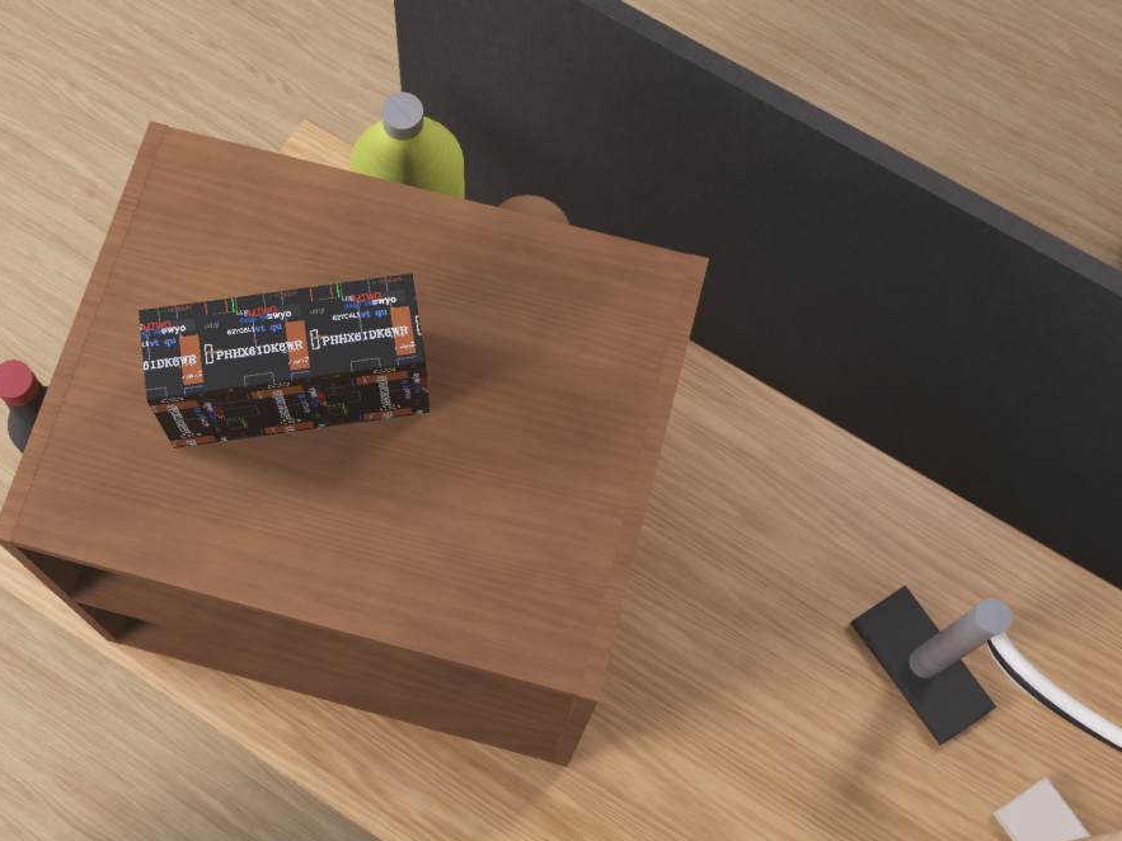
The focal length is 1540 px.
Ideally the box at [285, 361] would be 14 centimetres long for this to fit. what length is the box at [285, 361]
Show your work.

Depth ≈ 93.1 cm
Edge pixels: (145, 380), (422, 343)
Span in pixels = √((422 - 145)² + (380 - 343)²) = 279 px
Actual span = depth · span in pixels / focal length = 93.1 · 279 / 1540 = 16.9 cm
